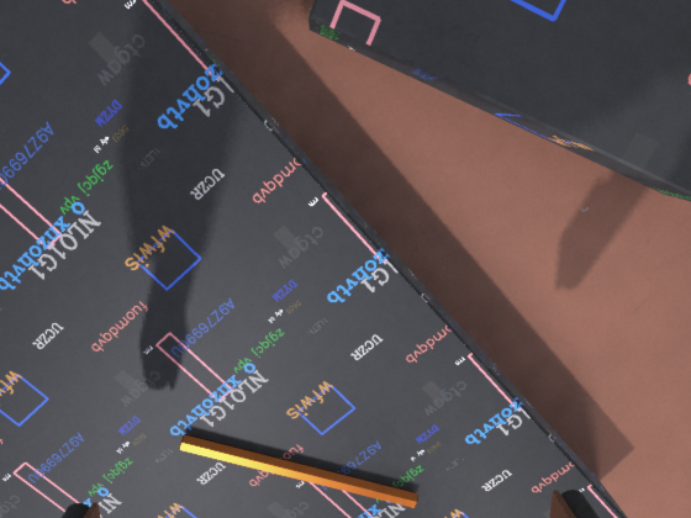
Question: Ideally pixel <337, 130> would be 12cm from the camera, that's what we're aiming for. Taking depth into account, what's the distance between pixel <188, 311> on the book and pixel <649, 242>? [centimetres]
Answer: Taking depth into account, pixel <188, 311> on the book and pixel <649, 242> are 14.9cm apart.

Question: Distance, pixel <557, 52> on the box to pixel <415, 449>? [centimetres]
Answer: Pixel <557, 52> on the box and pixel <415, 449> are 11.9cm apart.

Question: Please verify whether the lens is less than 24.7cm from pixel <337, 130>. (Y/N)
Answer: Y

